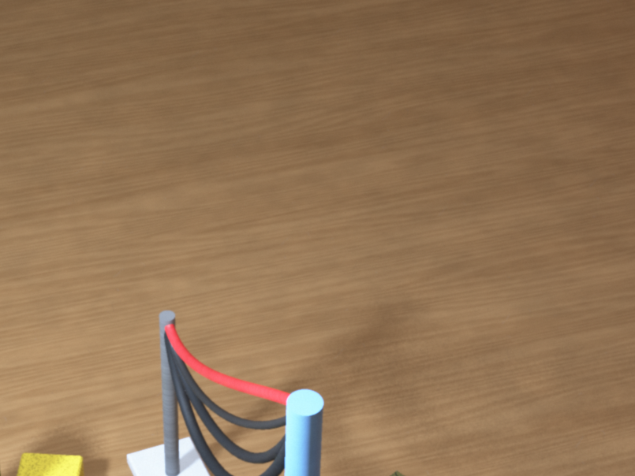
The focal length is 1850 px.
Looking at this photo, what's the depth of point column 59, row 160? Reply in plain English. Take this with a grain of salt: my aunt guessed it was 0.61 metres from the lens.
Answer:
I'd estimate 2.25 metres.
